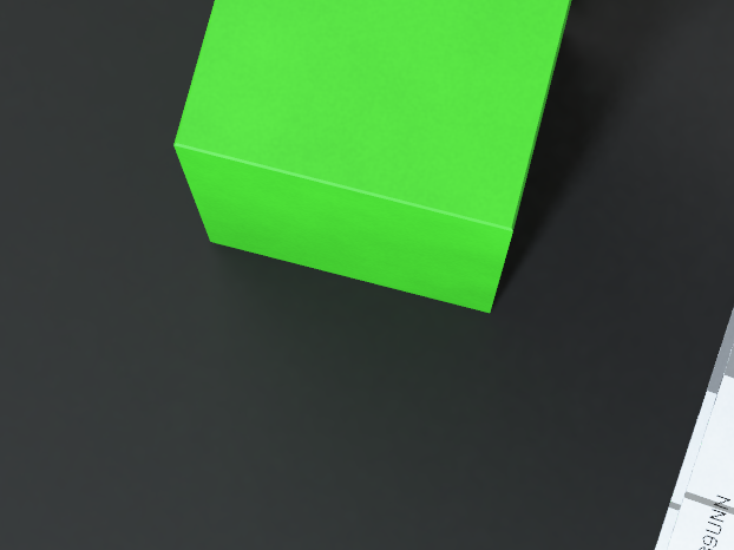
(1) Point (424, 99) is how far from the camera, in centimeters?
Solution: Approximately 37.1 cm
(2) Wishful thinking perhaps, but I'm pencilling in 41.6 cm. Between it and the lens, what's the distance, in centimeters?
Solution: Approximately 37.1 cm
